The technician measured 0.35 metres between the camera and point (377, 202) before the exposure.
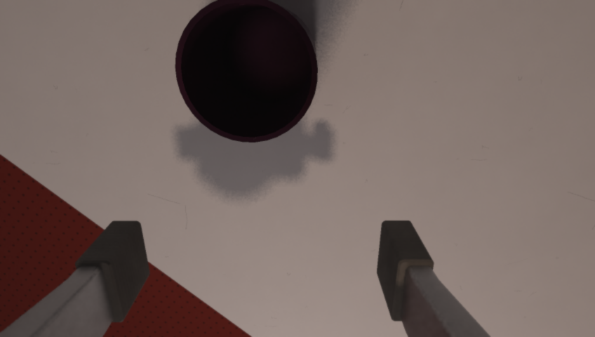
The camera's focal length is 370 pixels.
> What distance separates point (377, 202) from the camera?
0.35 metres
